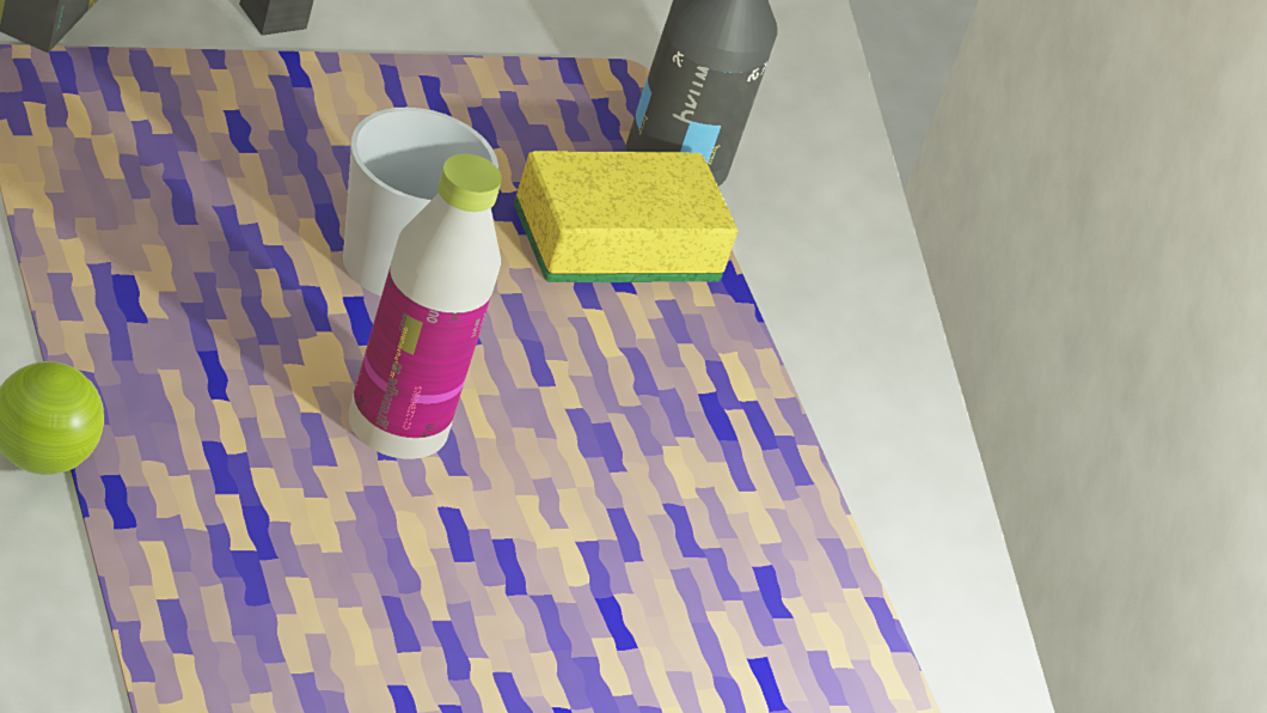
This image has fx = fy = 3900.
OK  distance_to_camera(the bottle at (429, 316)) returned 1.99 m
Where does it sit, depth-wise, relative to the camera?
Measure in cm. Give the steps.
Depth = 199.0 cm (given)
There's nothing to calculate: the depth is 199.0 cm.
